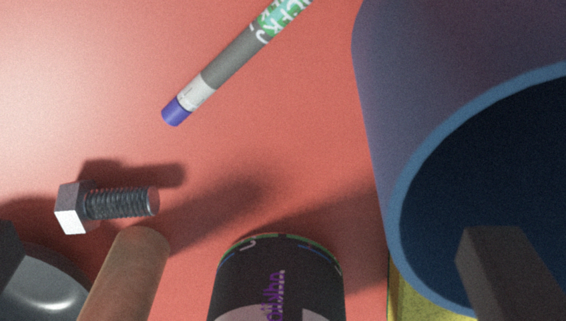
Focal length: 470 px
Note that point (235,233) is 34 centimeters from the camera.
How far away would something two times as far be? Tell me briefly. Going by the figure you gave, it's 68 centimeters.
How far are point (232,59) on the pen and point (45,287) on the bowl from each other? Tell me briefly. Straight line: 25.8 centimeters.
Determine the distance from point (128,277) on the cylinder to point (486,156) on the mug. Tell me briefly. Straight line: 22.5 centimeters.
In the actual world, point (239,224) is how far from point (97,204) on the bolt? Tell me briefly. Straight line: 9.5 centimeters.
